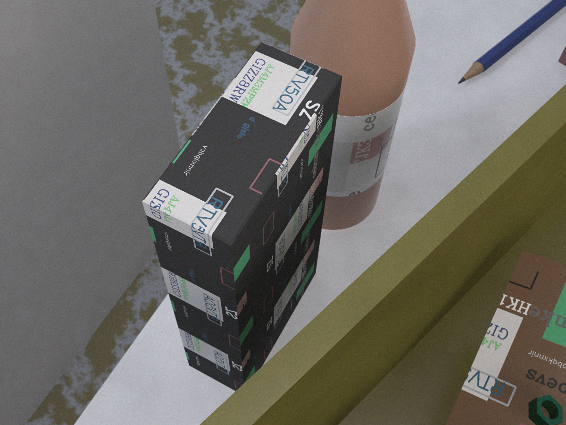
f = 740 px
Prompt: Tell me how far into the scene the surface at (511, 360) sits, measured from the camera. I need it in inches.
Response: 13.7 inches

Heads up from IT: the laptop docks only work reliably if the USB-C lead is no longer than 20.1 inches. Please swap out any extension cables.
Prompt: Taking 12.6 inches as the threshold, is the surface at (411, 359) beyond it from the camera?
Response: yes

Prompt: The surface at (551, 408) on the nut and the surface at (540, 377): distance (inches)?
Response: 0.6 inches

